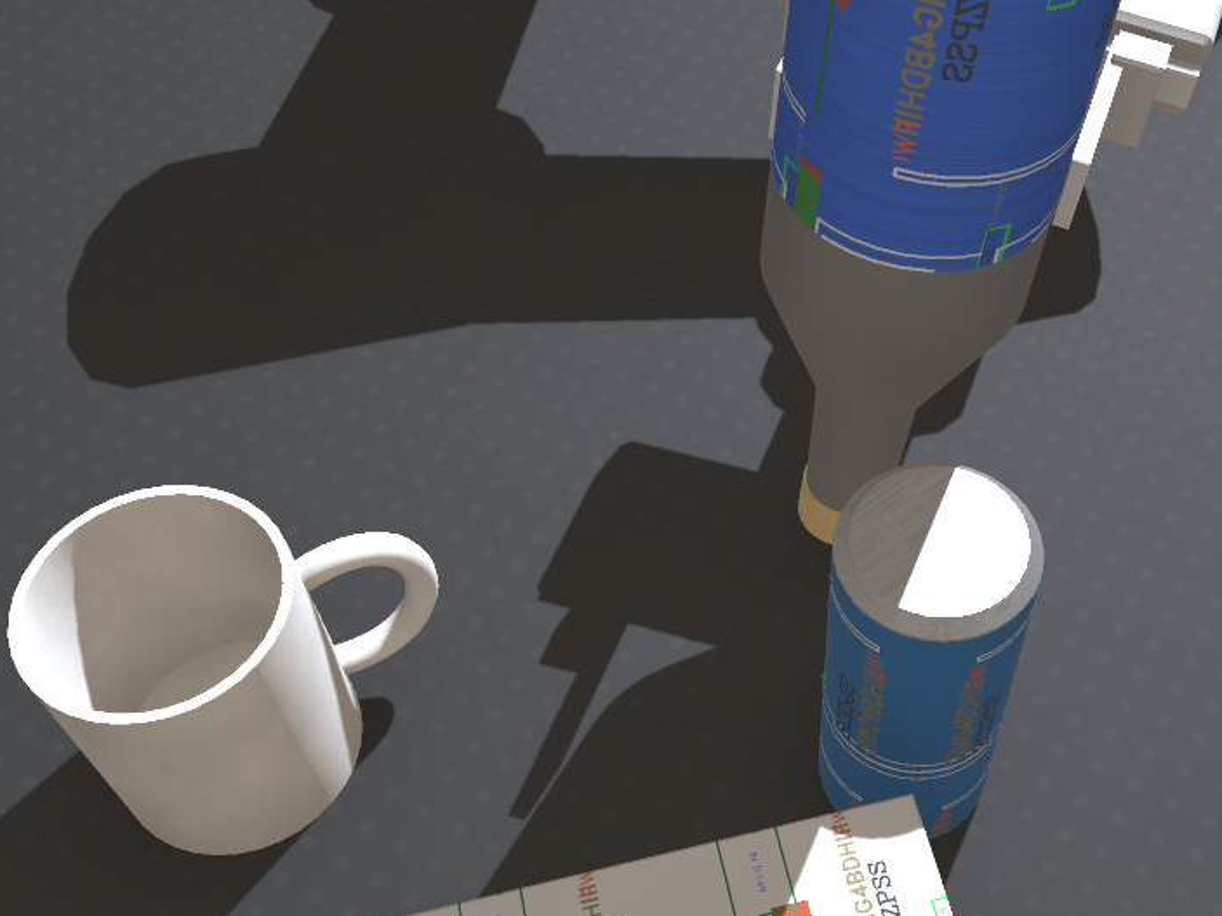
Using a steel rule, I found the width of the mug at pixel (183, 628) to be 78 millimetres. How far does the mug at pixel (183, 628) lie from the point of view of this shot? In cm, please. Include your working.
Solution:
Physical size ~ 7.8 cm, as given
Endpoints: (32, 563), (360, 727)
Size in the image = sqrt((360 - 32)**2 + (727 - 563)**2) = 367 px
Focal length ~ 1590 px
Depth = focal length * physical size / size in the image = 1590 * 7.8 / 367 = 33.8 cm
